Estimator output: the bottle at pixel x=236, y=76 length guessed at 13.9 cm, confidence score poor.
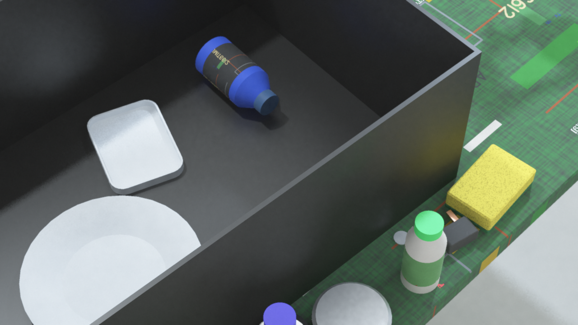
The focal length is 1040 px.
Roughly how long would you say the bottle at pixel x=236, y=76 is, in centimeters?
12.1
